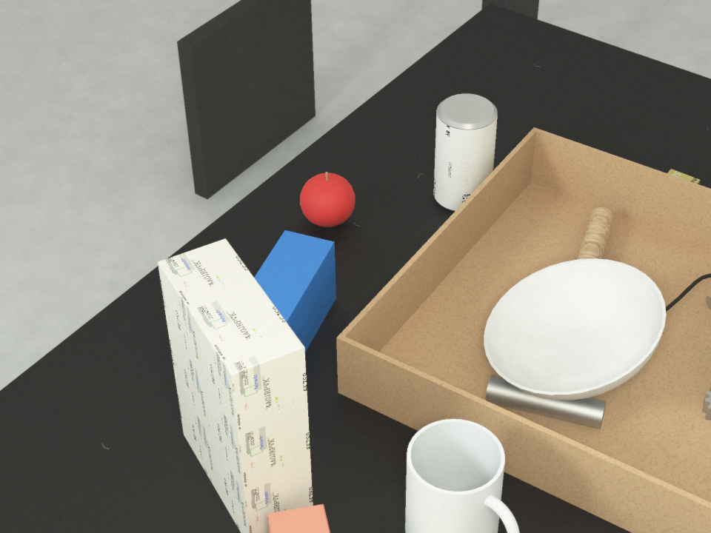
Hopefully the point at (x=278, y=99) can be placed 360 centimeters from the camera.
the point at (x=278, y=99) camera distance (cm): 303
